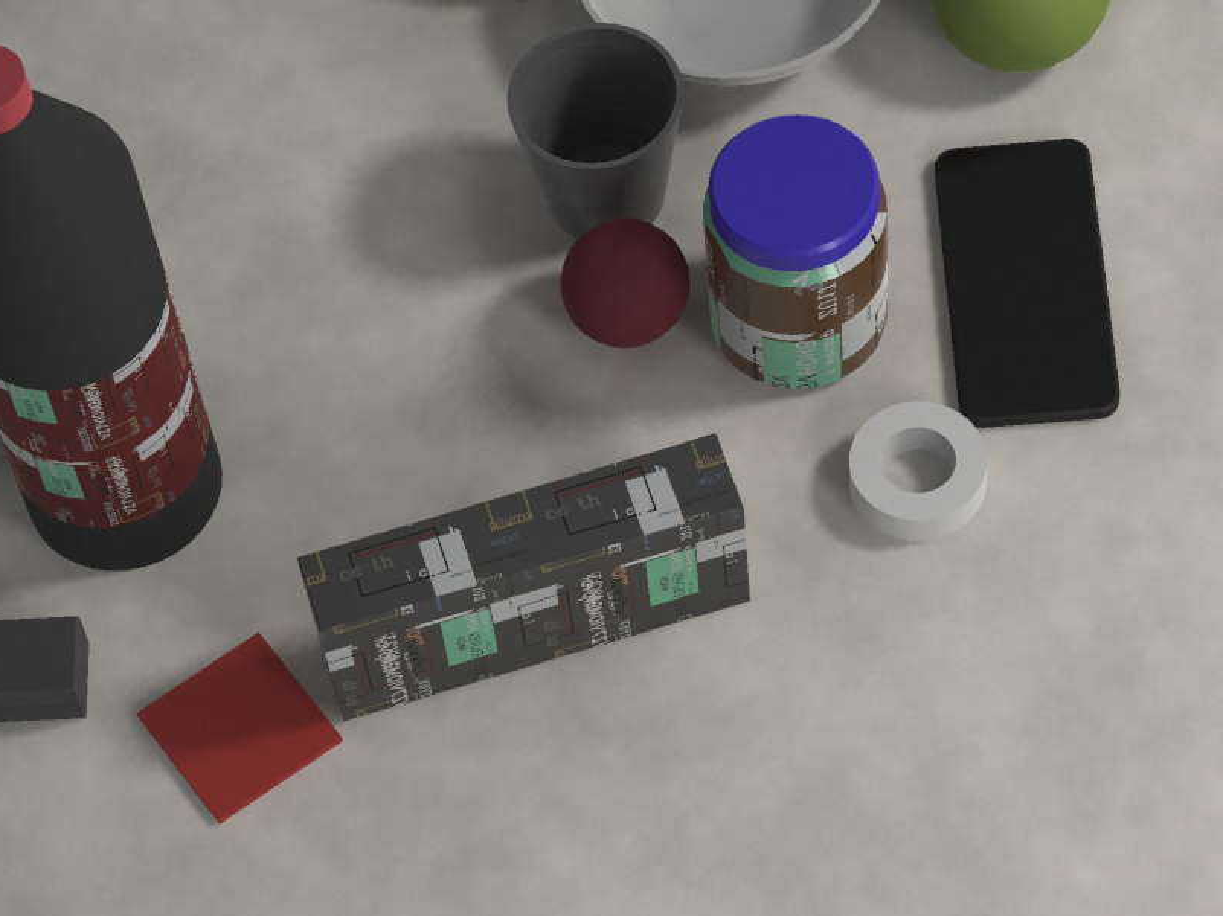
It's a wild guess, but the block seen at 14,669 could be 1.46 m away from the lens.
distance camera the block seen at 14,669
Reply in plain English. Its depth is about 1.73 m.
